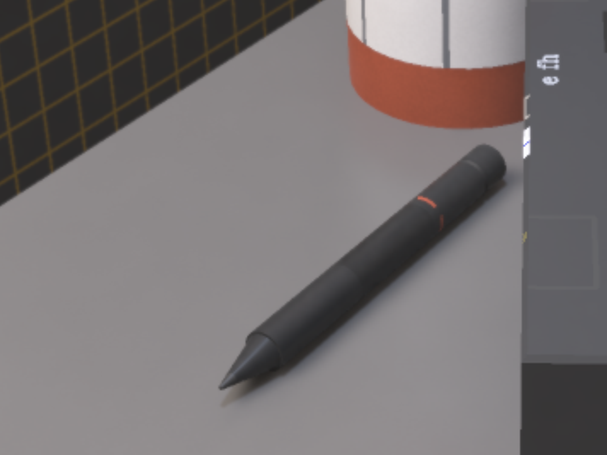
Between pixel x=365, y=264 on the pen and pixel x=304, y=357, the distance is 24 millimeters.
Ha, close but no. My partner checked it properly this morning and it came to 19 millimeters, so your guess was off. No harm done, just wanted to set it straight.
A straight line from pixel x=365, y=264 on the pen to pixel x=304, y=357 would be 19 millimeters long.
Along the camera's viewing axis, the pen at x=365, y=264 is 347 millimeters out.
